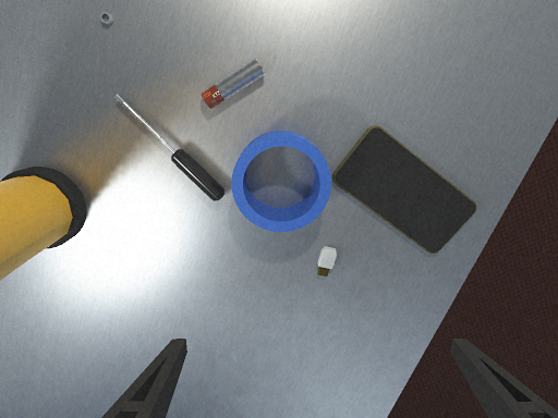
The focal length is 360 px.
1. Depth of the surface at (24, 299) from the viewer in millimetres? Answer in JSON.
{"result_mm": 433}
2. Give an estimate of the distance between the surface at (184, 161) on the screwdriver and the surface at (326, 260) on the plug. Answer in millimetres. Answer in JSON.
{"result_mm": 194}
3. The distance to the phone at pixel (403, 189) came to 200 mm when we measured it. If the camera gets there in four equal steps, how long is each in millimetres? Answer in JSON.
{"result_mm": 50}
